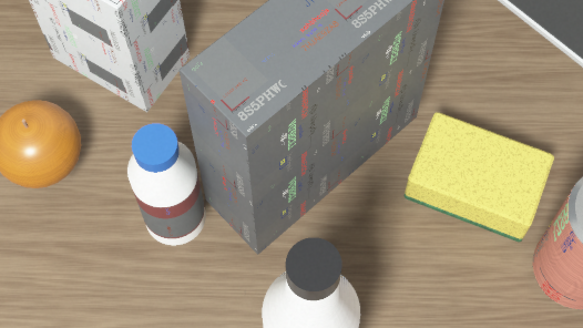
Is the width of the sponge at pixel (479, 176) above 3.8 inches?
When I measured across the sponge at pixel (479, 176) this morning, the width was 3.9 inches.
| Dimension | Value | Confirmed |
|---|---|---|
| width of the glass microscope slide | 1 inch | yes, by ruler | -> Yes
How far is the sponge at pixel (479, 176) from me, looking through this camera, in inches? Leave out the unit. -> 32.4
